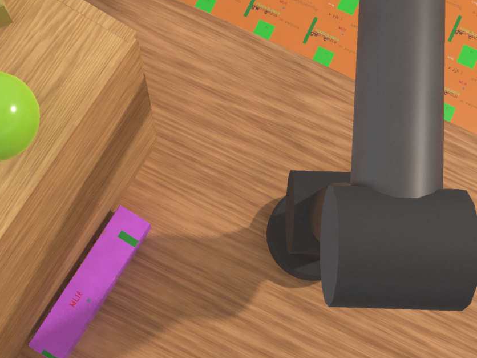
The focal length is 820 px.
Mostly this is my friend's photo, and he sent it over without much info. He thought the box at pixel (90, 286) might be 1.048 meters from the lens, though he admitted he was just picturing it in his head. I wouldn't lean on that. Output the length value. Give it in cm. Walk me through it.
Distance ≈ 102.8 cm
Edge pixels: (44, 356), (136, 214)
Size in pixels = √((136 - 44)² + (356 - 214)²) = 169 px
True size = distance · size in pixels / focal length = 102.8 · 169 / 820 = 21.2 cm
